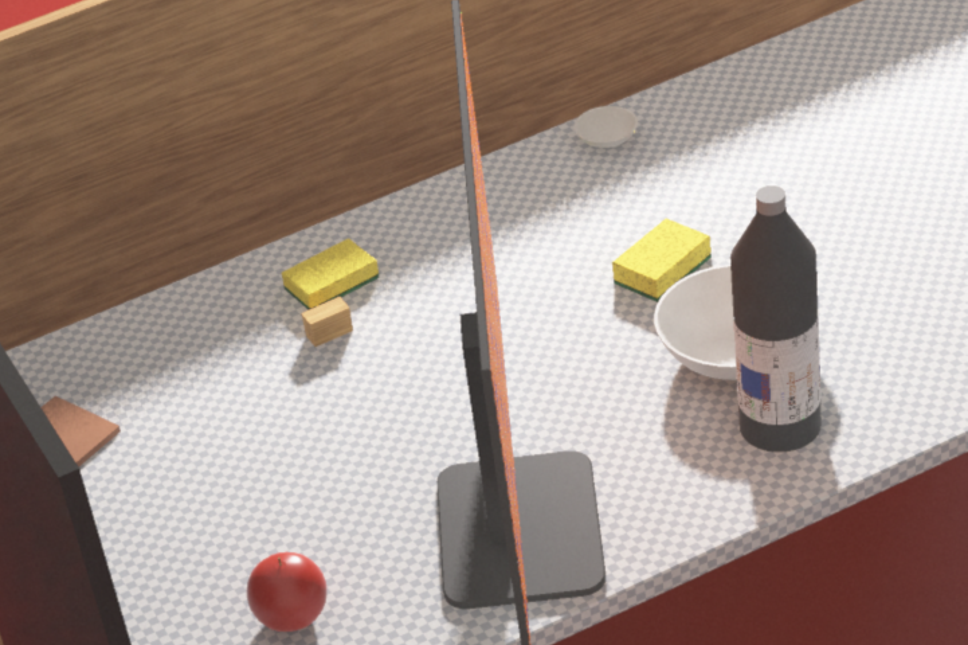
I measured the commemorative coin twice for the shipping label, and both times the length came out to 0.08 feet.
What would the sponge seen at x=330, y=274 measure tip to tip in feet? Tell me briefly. Approximately 0.3 feet.
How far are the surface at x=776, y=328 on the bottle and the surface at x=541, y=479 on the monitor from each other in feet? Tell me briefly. About 1 foot.
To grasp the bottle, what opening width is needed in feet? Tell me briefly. Probably around 0.3 feet.
